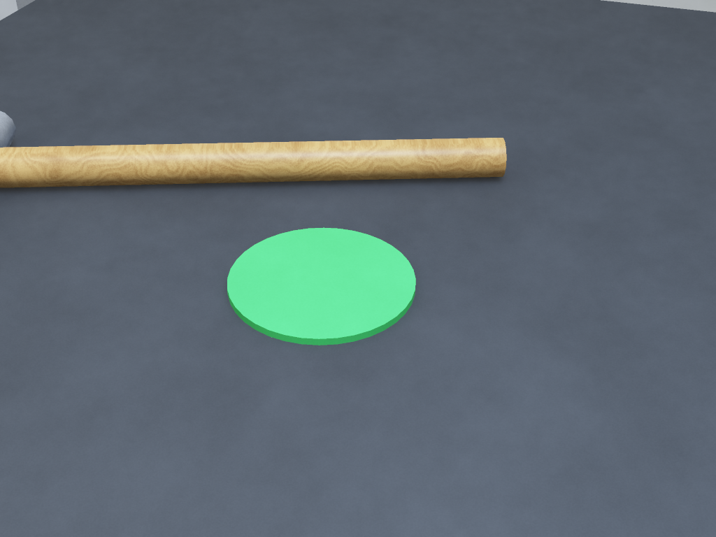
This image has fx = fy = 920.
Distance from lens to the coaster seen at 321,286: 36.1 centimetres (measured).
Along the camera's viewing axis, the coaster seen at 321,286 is 36.1 centimetres out.
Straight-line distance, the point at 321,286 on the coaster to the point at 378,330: 3.3 centimetres.
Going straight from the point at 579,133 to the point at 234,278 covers 21.2 centimetres.
